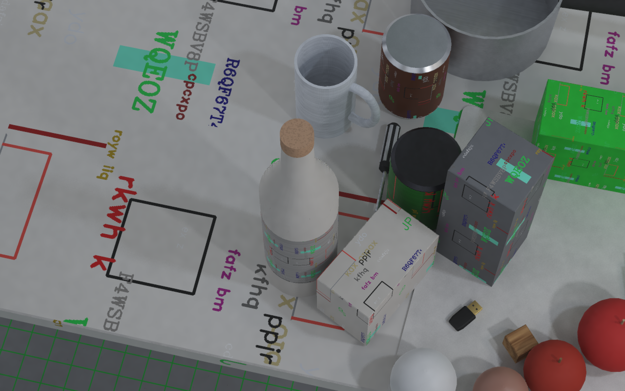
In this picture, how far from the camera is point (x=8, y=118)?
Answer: approx. 153 cm
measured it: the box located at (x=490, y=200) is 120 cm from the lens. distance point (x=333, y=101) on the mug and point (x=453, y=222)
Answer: approx. 18 cm
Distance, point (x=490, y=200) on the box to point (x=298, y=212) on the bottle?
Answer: approx. 17 cm
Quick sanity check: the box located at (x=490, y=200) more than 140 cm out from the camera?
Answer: no
